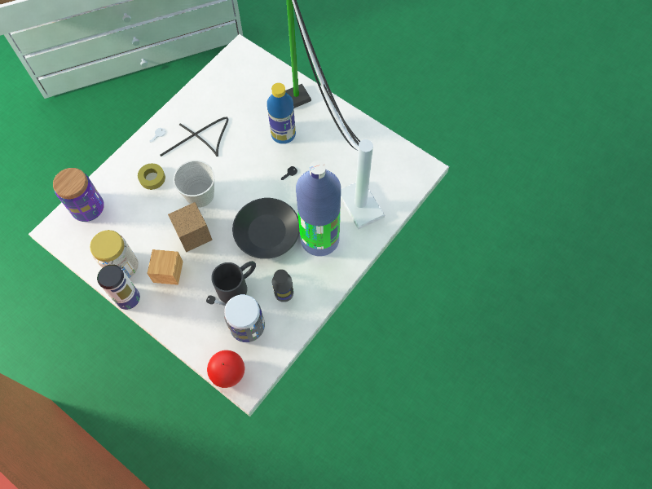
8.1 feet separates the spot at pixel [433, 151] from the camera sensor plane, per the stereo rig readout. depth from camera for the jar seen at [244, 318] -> 4.4 feet
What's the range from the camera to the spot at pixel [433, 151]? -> 8.1 feet
